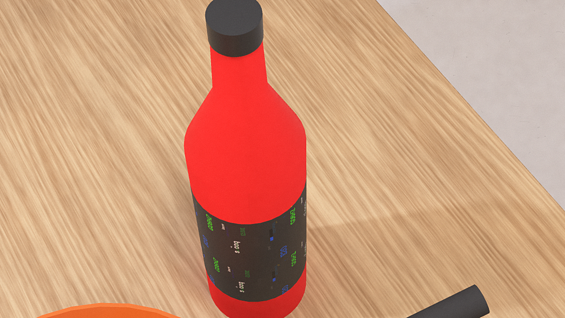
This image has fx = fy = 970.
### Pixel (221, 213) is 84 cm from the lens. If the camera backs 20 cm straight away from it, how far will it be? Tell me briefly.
It works out to 104 cm.

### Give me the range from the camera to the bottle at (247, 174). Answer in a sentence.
The camera is separated from the bottle at (247, 174) by 79.4 cm.

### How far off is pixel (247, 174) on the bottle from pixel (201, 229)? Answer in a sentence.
Measured point to point, pixel (247, 174) on the bottle and pixel (201, 229) are 12.8 cm apart.

